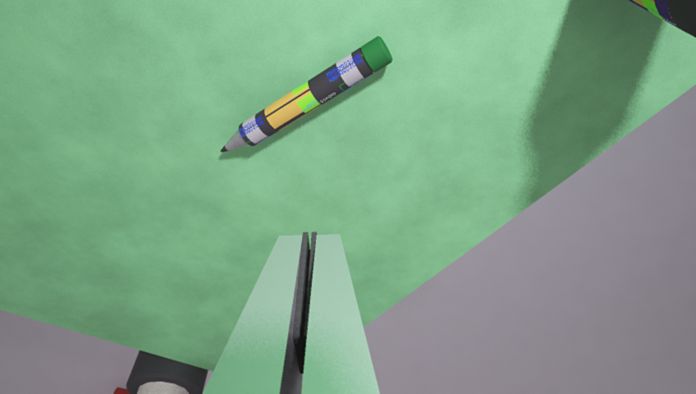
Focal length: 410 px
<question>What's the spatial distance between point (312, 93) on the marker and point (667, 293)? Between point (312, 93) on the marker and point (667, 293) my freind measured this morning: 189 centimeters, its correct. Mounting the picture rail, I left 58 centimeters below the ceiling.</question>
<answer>189 centimeters</answer>
